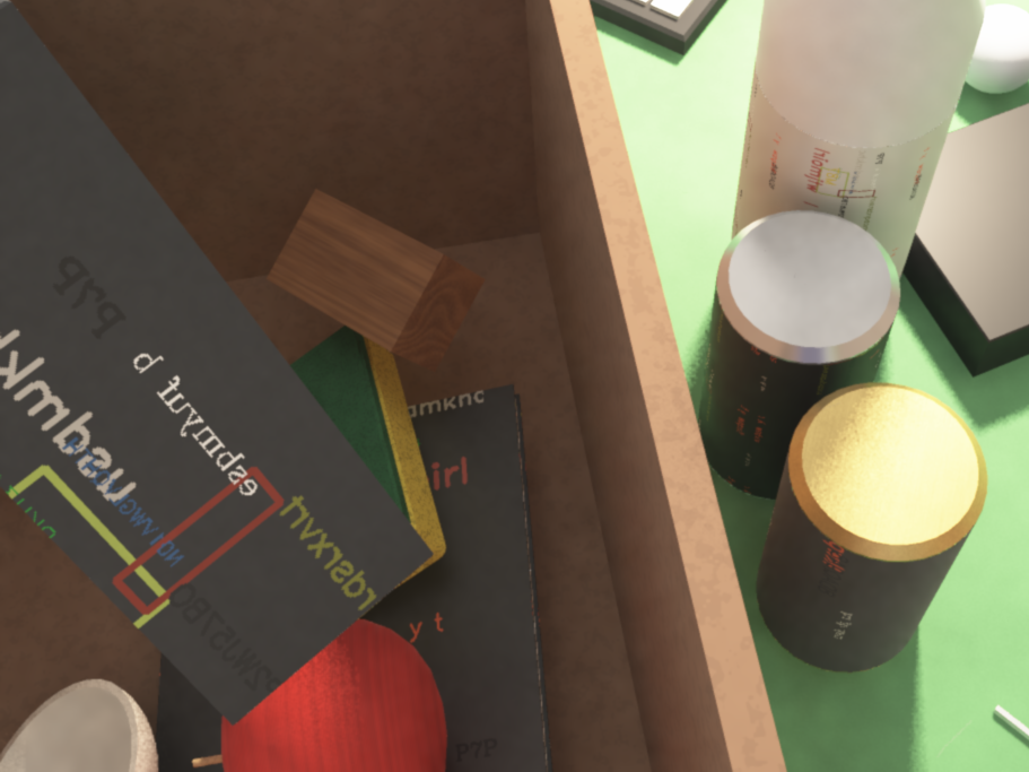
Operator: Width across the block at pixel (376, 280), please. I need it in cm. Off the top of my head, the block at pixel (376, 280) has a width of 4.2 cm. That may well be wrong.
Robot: 4.1
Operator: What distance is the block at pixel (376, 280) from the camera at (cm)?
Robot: 53.4
